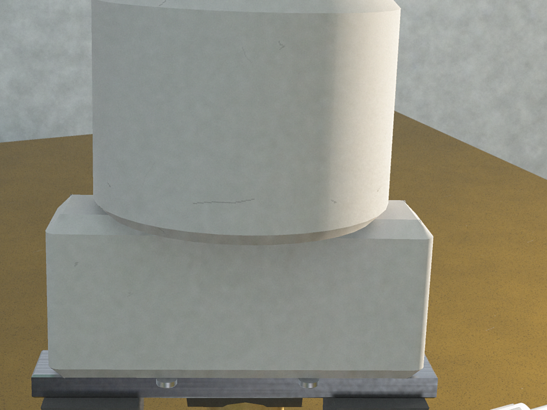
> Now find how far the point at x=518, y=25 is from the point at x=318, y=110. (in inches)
138.5
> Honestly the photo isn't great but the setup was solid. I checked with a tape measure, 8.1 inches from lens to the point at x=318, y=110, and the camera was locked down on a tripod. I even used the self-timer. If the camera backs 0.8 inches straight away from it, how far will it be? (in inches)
8.9
